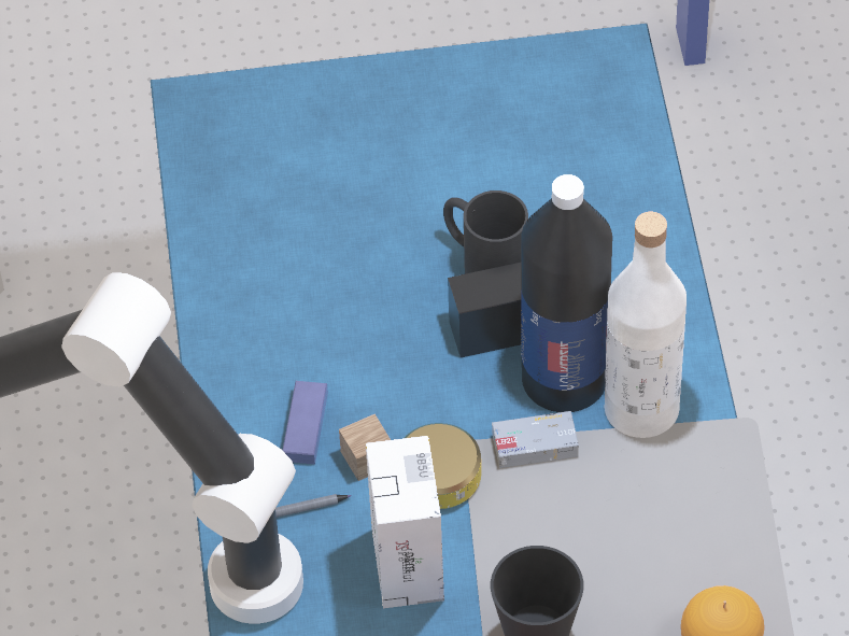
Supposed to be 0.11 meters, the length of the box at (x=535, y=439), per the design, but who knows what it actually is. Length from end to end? 0.08 meters
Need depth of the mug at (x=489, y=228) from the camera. 3.33 meters
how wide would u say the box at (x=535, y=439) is 0.05 meters
